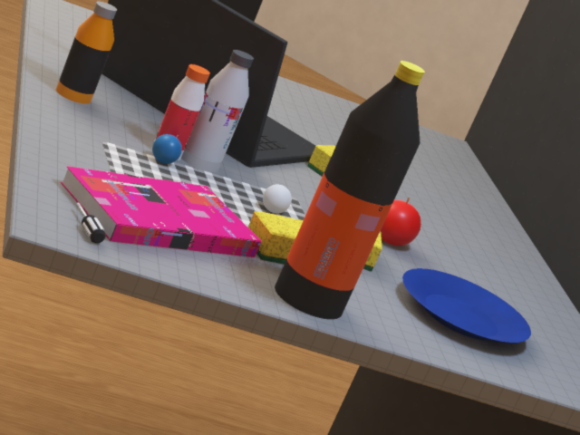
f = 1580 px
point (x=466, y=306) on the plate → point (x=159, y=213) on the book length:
0.44 m
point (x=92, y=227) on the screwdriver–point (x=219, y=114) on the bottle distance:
0.4 m
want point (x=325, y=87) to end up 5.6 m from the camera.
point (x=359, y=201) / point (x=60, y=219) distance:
0.34 m
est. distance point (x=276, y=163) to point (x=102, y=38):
0.32 m
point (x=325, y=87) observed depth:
5.65 m
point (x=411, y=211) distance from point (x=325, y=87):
3.51 m
